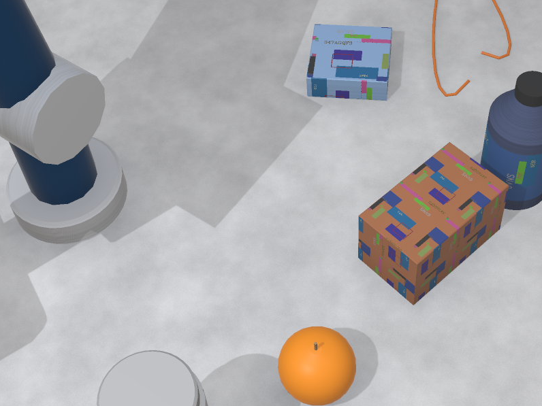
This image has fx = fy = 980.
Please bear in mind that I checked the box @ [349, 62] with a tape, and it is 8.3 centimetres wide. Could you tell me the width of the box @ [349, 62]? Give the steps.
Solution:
True size ≈ 8.3 cm (from the question)
So the width is 8.3 cm.
